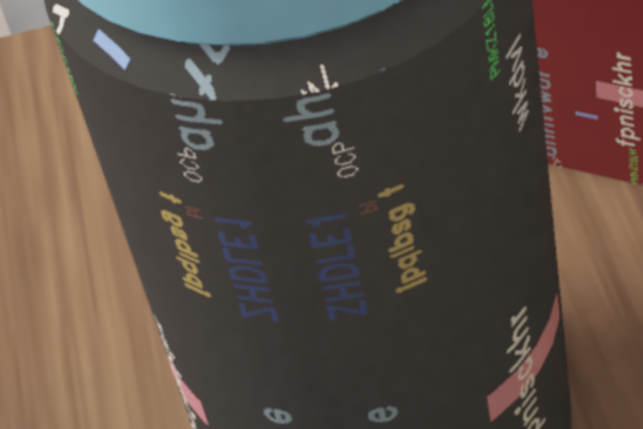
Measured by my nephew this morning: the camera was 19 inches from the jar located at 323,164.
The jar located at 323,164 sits 19 inches from the camera.
